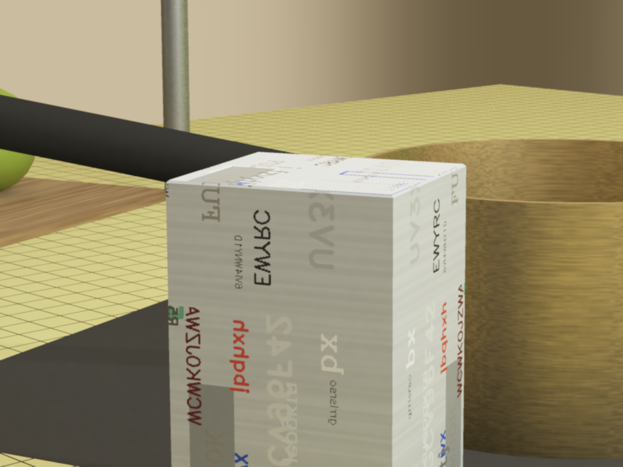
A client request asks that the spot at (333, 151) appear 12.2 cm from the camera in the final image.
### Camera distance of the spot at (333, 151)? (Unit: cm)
143.6

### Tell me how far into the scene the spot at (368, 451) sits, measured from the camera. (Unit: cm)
53.2

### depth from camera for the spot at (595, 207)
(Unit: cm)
63.7

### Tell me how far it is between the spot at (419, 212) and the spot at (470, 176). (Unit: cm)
26.4

